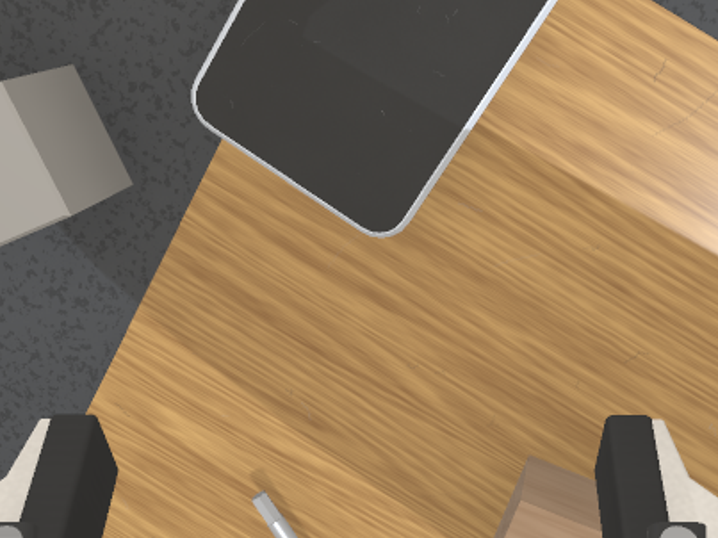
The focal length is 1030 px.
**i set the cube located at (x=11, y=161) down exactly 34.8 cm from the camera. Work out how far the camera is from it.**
34.8 cm.

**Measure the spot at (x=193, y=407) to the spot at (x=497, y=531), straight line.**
It comes to 13 cm.

